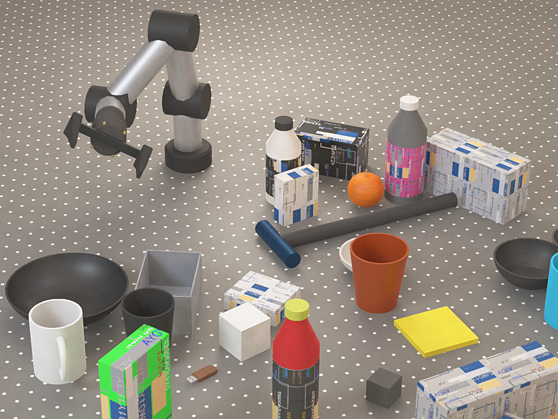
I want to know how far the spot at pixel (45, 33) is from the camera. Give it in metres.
about 2.93 m

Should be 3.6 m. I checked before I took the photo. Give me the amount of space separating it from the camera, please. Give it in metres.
3.6 m

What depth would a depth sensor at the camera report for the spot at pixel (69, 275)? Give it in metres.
about 2.59 m

